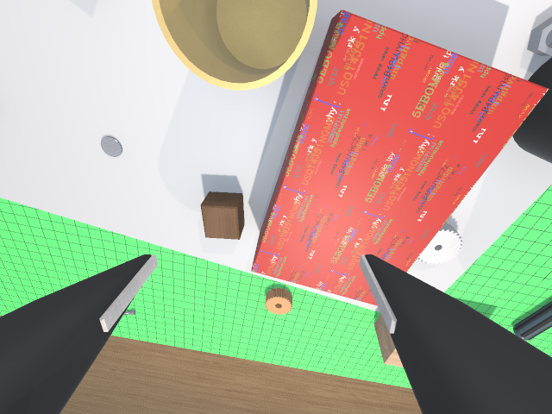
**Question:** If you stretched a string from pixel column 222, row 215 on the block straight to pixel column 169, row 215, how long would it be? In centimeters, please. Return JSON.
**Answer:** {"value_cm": 7.4}

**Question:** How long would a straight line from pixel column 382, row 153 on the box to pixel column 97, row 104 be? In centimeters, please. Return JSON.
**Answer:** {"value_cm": 22.8}

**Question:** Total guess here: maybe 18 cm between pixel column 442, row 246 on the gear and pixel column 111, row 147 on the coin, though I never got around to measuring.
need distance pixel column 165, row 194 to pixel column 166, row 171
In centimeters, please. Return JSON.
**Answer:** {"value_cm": 2.6}

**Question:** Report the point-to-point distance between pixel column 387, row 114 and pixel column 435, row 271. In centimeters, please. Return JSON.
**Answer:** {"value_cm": 20.8}

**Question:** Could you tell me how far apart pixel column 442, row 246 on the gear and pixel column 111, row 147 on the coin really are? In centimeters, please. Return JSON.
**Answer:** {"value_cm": 31.7}

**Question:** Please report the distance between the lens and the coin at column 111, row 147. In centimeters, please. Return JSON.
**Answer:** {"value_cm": 24.2}

